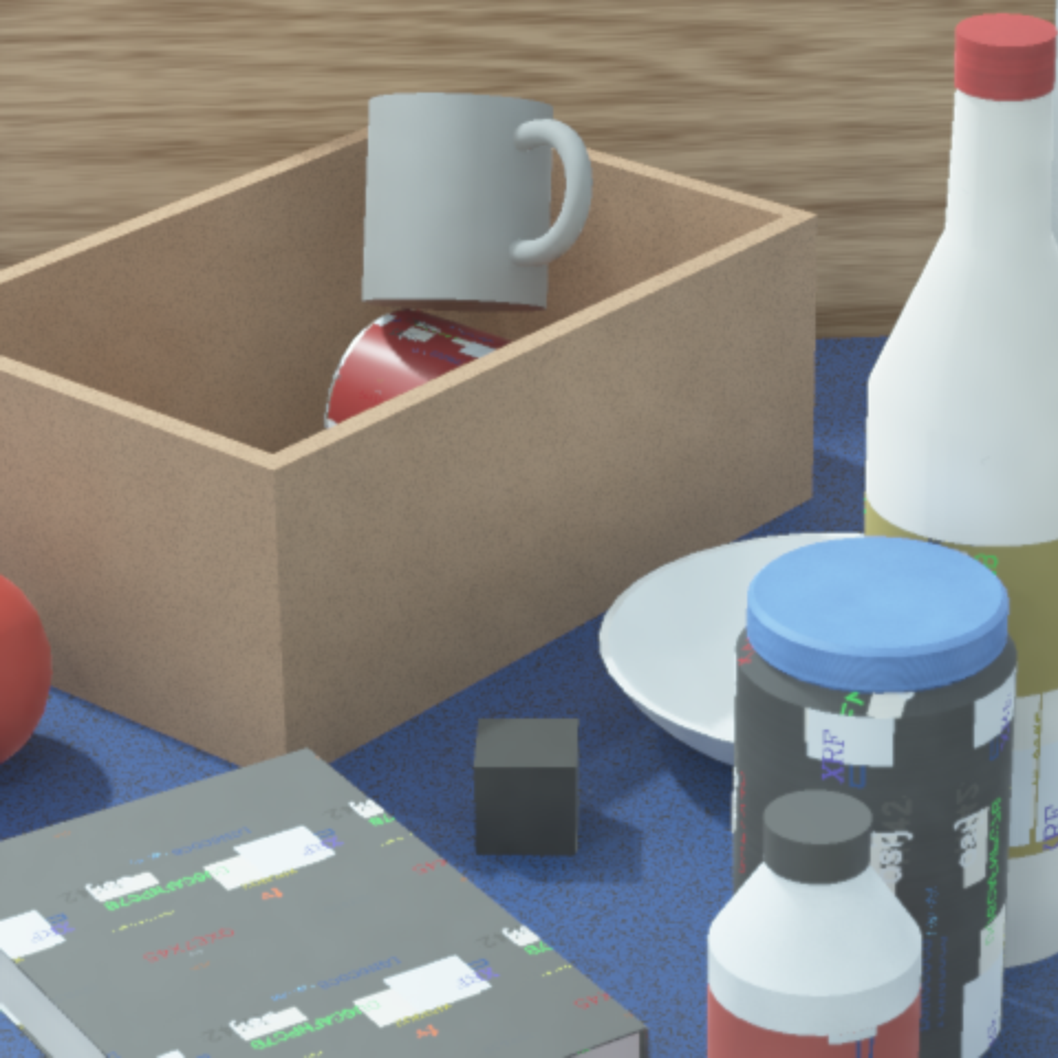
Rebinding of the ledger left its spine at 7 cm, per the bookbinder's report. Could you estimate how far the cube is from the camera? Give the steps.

True span ≈ 3.4 cm
Opposite edges: (474, 786), (578, 786)
Span in the image = 578 − 474 = 104 px
Focal length ≈ 4070 px
Depth = focal length × true span ÷ span in the image = 4070 × 3.4 ÷ 104 = 133.1 cm
